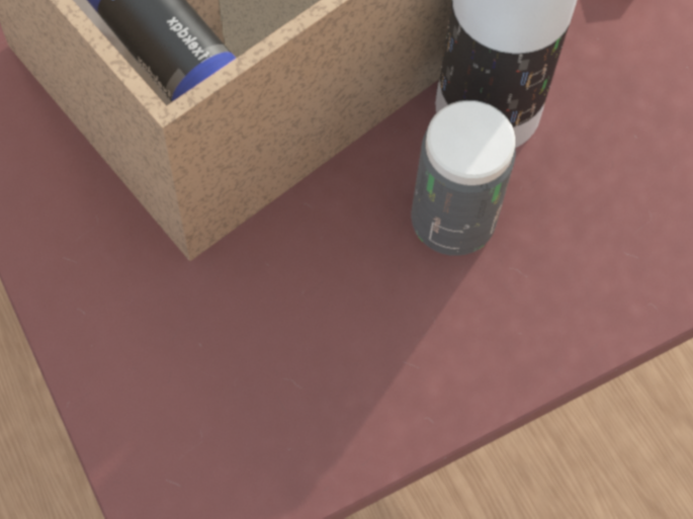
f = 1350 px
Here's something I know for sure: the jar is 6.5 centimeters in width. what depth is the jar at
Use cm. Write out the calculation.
Real size = 6.5 cm (given)
Edges: (418, 167), (506, 189)
Size in pixels = √((506 - 418)² + (189 - 167)²) = 91 px
Depth = focal length × real size / size in pixels = 1350 × 6.5 / 91 = 96.4 cm
